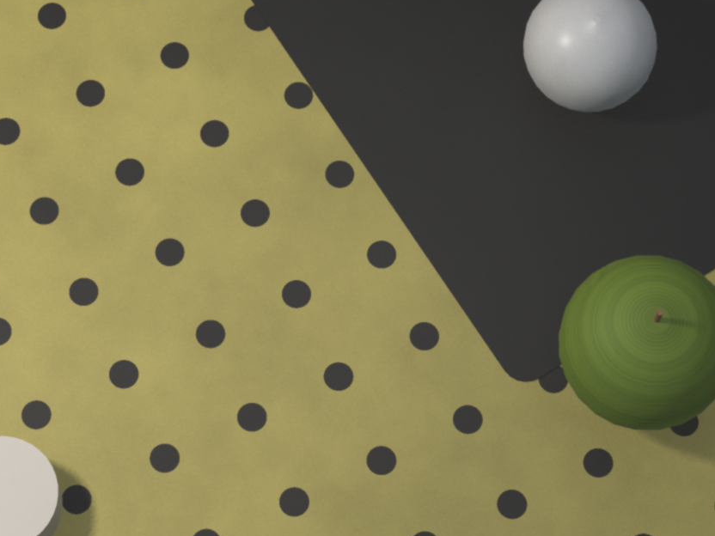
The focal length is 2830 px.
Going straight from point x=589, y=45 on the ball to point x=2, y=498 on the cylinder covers 308 mm.
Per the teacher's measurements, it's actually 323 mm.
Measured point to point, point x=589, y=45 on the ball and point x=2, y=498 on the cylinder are 323 mm apart.
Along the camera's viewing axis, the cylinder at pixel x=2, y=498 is 1210 mm out.
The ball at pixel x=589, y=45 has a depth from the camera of 1244 mm.
